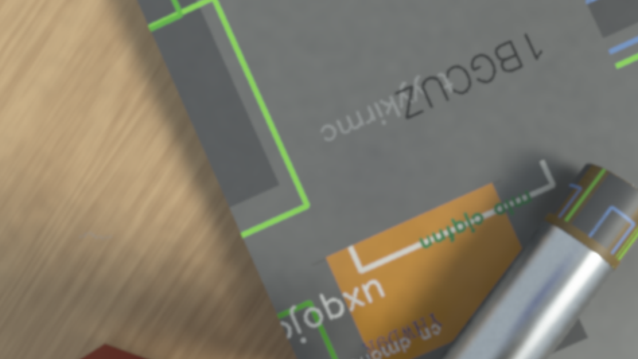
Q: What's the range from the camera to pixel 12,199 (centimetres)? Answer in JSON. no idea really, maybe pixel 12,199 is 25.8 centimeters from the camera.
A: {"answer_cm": 18.4}
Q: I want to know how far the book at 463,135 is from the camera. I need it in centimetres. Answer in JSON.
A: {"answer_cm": 16.4}
